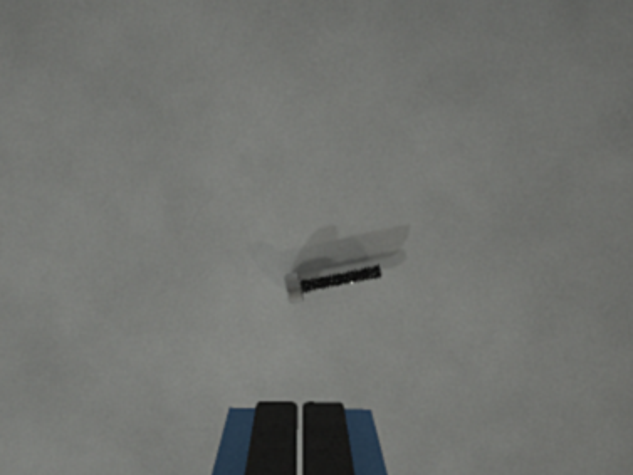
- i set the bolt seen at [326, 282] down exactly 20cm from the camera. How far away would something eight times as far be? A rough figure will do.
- 160cm
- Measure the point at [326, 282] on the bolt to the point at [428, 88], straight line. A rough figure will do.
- 8cm
